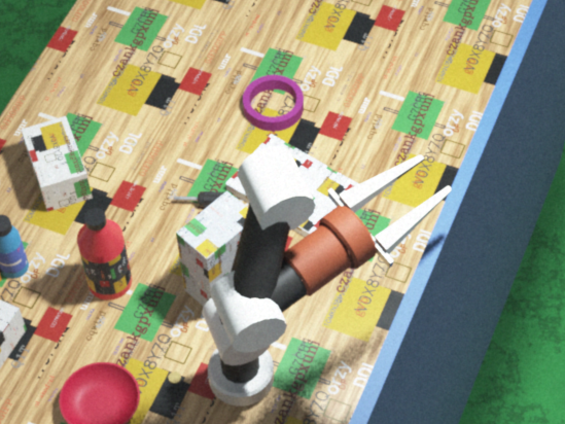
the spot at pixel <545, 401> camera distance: 3.04 metres
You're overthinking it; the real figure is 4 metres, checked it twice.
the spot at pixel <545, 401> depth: 4 metres
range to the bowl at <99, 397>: 2.7 metres
